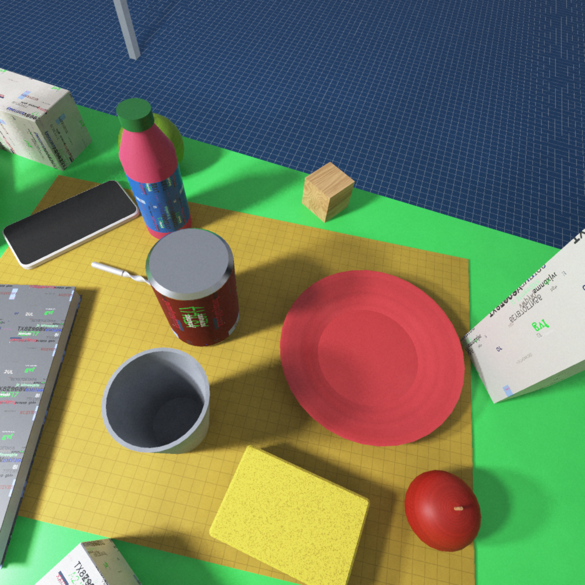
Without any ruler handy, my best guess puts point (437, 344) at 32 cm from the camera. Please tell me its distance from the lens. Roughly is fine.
42 cm

